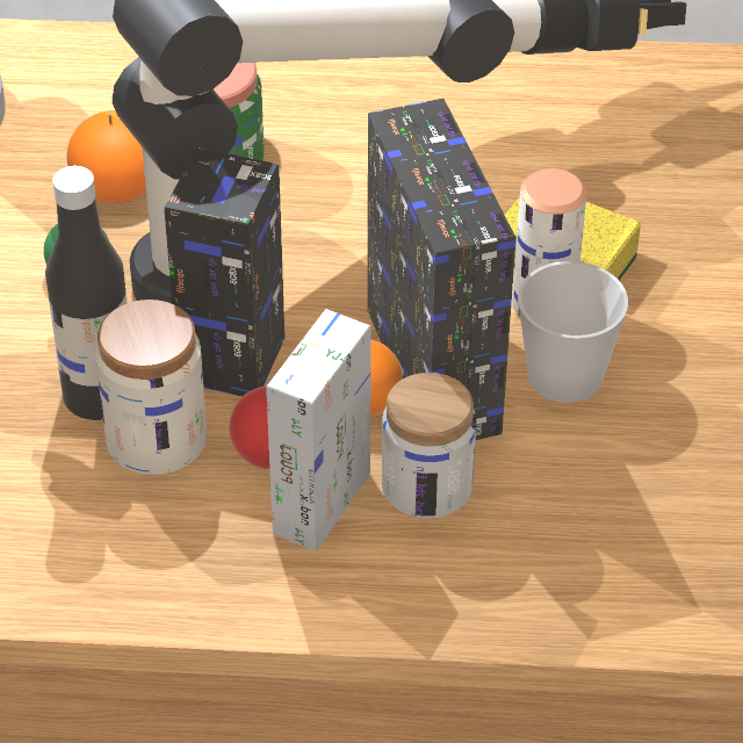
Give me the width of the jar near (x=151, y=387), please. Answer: 0.08 m.
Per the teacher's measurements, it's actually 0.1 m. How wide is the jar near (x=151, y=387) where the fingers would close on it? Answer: 0.1 m.
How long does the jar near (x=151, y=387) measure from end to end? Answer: 0.18 m.
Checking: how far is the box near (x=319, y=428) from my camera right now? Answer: 2.03 m.
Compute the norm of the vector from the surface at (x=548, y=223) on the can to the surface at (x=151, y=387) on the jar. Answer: 0.44 m.
